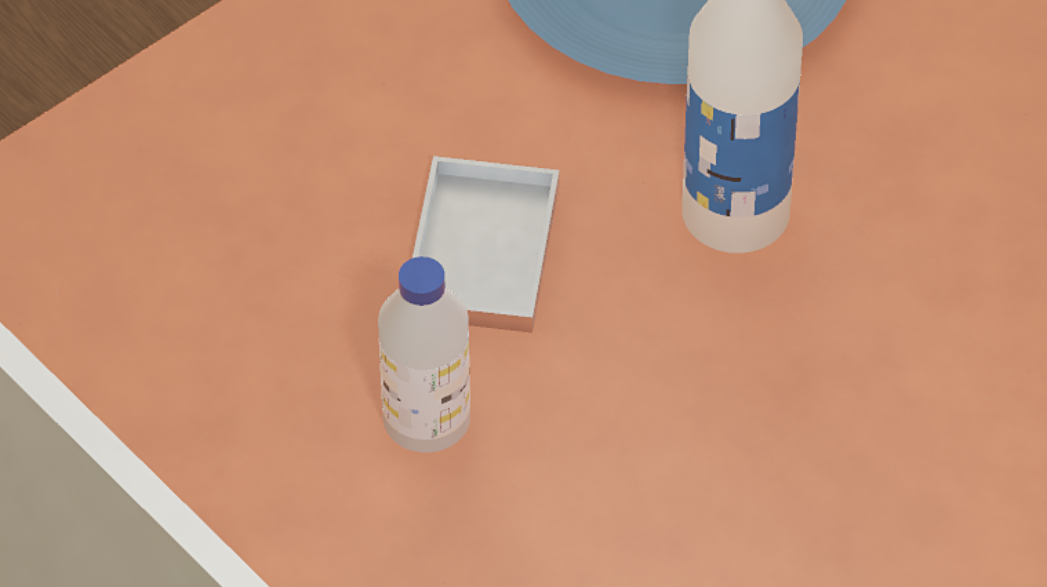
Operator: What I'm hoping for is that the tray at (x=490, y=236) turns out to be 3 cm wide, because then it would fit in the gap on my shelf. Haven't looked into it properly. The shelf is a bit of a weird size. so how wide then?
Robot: 9 cm
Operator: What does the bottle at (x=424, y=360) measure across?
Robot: 6 cm
